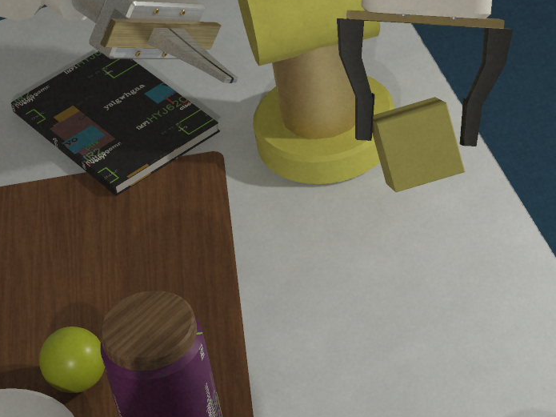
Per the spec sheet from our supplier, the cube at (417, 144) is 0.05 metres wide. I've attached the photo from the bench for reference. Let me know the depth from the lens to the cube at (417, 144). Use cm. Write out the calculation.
Actual size ≈ 5.0 cm (from the question)
Opposite edges: (378, 155), (454, 133)
Size in pixels = √((454 − 378)² + (155 − 133)²) = 79 px
Focal length ≈ 1920 px
Depth = focal length × actual size / size in pixels = 1920 × 5.0 / 79 = 121.5 cm
